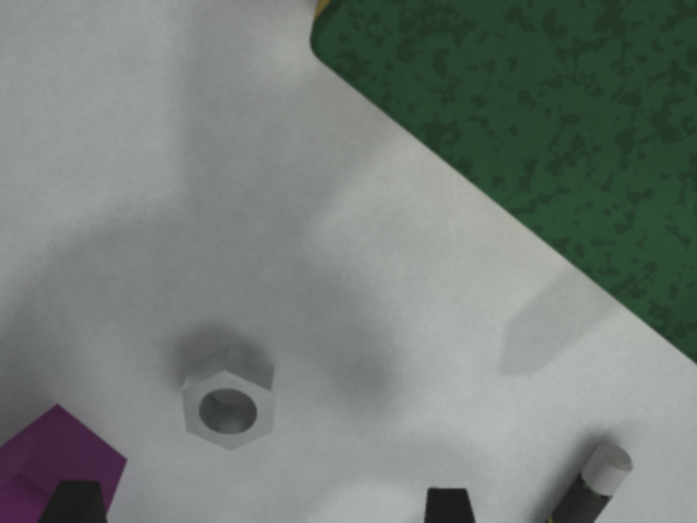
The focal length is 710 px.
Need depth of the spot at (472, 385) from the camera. 13.8 centimetres
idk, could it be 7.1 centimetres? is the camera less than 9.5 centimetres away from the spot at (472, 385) no
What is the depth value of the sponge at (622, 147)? 8.8 centimetres
